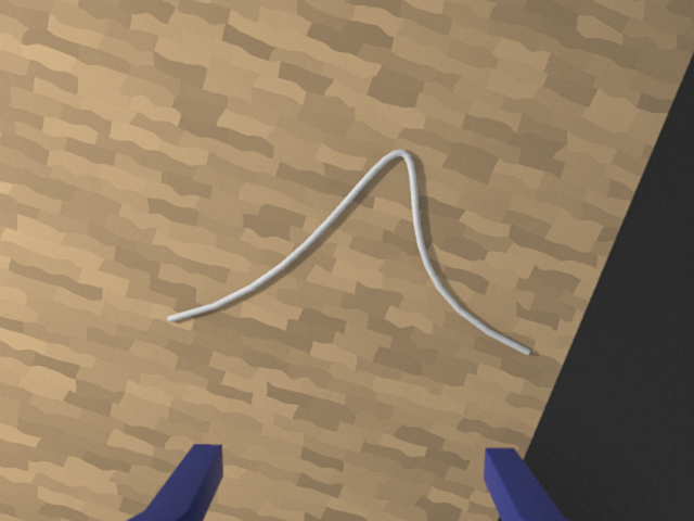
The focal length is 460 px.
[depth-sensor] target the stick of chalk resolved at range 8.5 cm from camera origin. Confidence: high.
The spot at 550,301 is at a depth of 35.7 cm.
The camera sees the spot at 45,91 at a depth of 33 cm.
